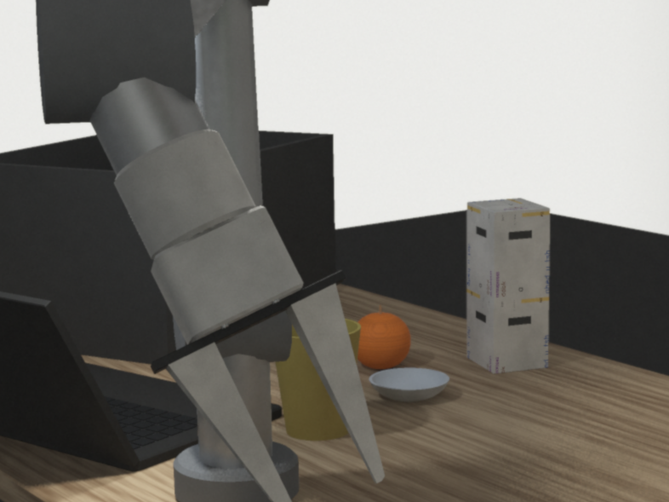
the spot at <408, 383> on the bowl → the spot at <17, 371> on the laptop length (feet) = 1.5
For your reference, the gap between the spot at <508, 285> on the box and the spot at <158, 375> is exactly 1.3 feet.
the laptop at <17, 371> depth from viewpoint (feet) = 4.6
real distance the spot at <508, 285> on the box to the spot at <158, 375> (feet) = 1.3
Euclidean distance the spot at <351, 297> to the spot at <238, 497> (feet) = 2.7
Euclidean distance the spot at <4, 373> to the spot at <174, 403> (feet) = 0.7
